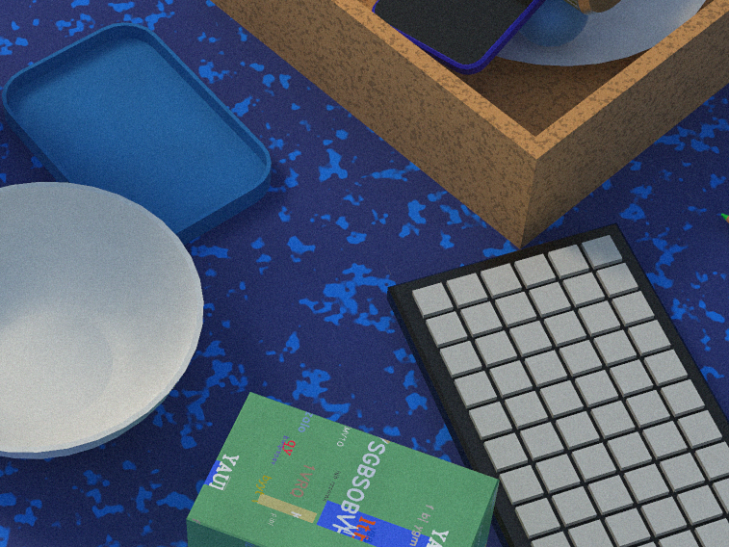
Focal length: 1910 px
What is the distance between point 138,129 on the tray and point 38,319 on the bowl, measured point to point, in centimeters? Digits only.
13.6
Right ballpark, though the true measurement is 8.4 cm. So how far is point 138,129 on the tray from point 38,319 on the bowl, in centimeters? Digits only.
8.4
